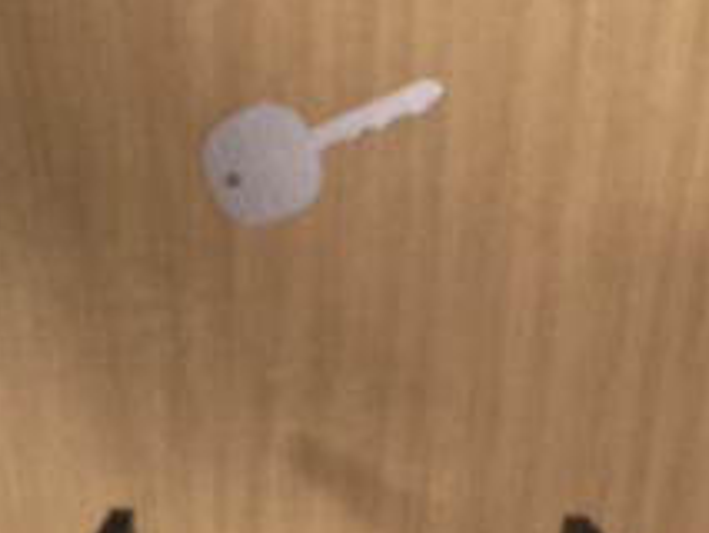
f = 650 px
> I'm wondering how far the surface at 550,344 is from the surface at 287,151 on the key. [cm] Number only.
9.1
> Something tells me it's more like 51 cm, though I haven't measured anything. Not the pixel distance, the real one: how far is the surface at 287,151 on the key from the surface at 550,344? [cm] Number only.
9.1
